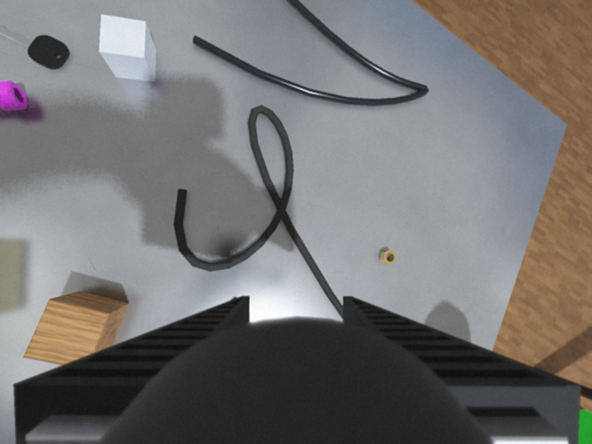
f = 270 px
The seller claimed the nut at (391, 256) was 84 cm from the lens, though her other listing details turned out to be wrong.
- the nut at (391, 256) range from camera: 25.3 cm
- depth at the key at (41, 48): 20.2 cm
